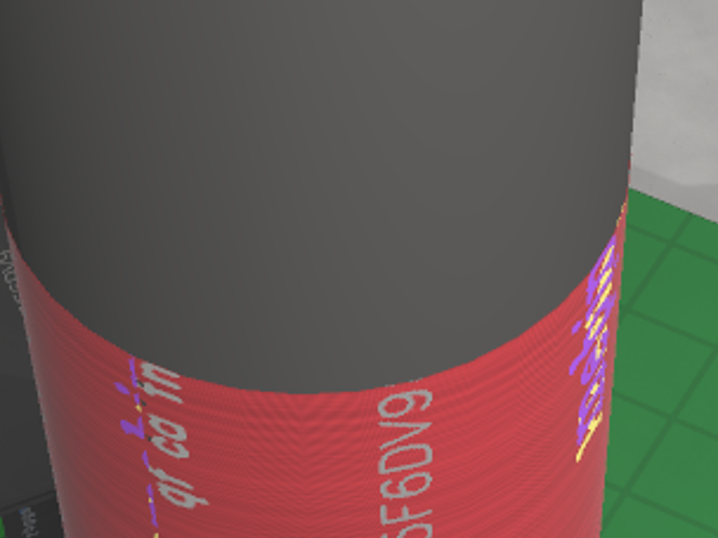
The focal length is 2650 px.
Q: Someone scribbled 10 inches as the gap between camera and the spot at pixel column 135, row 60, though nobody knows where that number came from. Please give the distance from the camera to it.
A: 12 inches
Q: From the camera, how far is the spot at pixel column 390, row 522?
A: 14.5 inches
